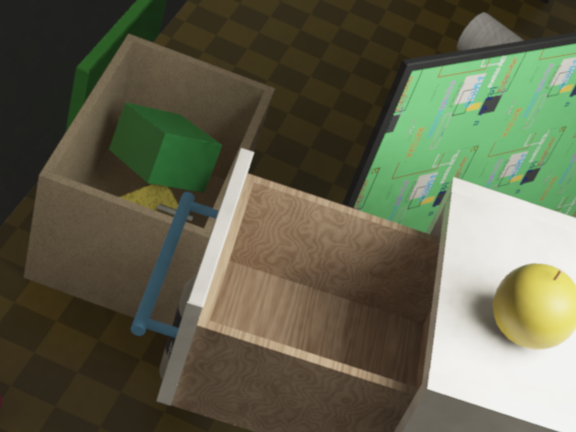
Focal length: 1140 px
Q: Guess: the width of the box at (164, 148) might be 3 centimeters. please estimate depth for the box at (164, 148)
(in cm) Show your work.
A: Real size ≈ 13.2 cm
Edge pixels: (115, 131), (213, 165)
Size in pixels = √((213 - 115)² + (165 - 131)²) = 104 px
Distance from the camera = focal length · real size / size in pixels = 1140 · 13.2 / 104 = 144.7 cm
